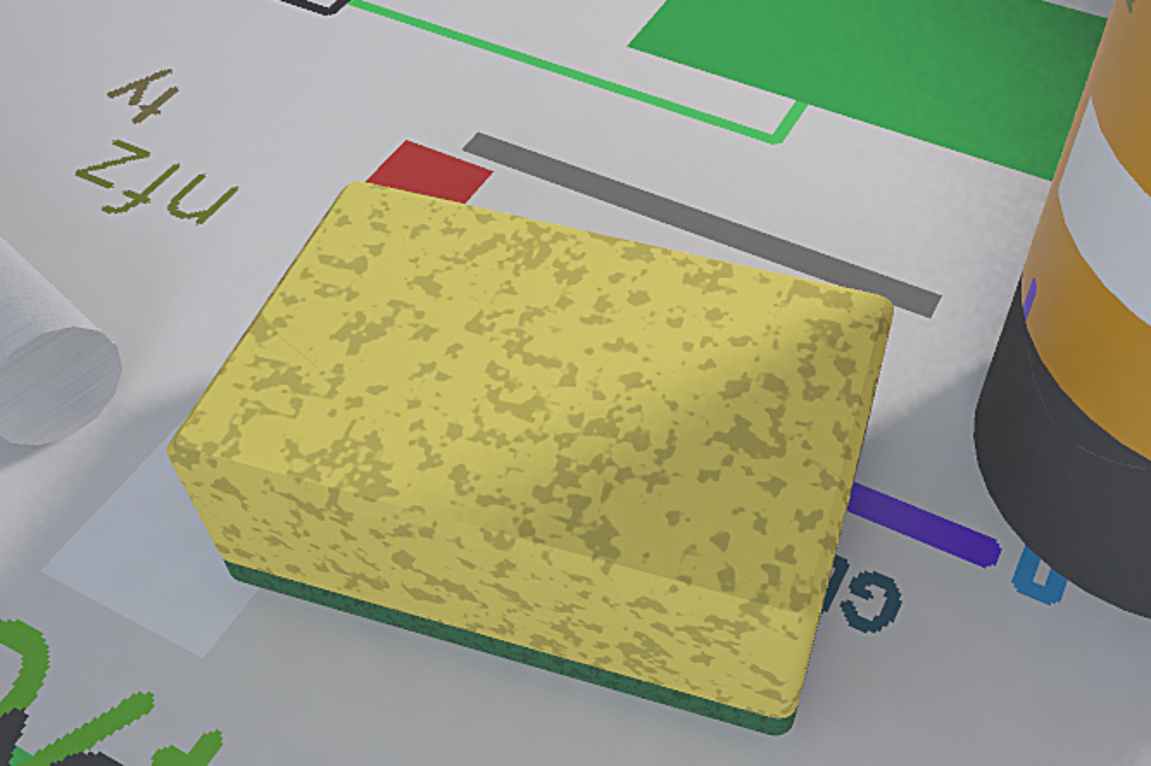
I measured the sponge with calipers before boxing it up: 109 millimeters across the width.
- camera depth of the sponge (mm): 202
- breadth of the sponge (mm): 109
